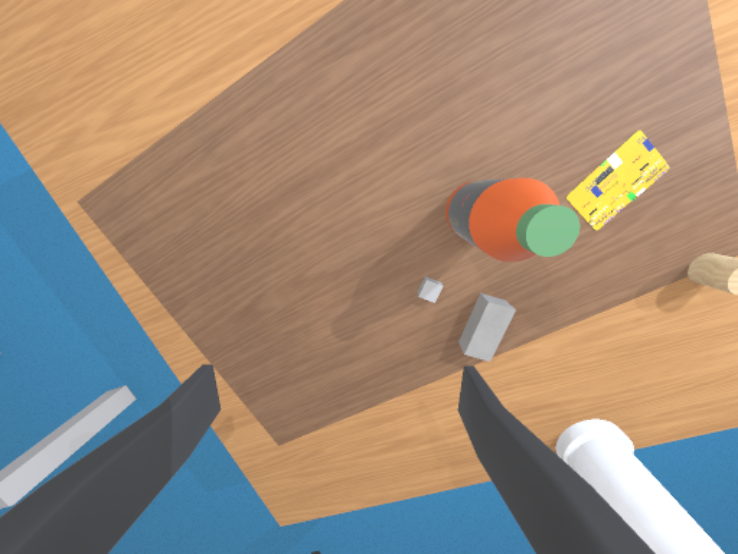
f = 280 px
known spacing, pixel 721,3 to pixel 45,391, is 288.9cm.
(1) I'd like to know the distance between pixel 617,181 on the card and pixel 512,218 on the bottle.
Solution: About 28.3cm.
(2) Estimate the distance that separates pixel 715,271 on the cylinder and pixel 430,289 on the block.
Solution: About 40cm.
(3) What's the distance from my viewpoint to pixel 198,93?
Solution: About 39.3cm.
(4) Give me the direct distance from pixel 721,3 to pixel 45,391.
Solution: 288.9cm.
